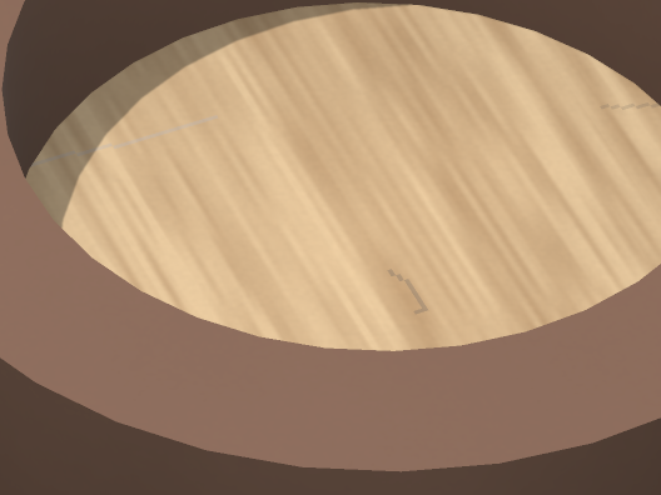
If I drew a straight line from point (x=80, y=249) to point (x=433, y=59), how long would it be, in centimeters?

6.9

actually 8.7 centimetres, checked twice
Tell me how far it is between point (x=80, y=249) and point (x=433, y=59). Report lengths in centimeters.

8.7

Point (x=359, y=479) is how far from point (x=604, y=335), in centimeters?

3.8

